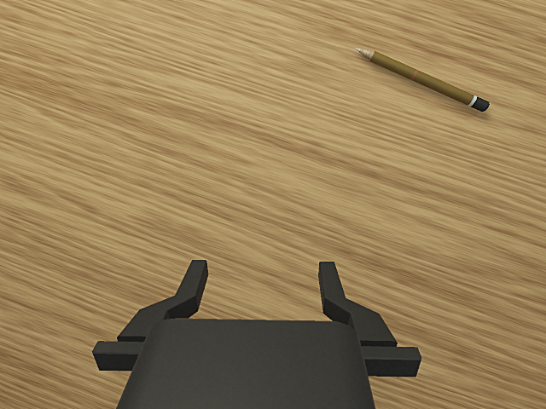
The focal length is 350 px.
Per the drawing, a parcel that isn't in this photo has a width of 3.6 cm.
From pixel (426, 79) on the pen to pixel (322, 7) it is 9 cm.
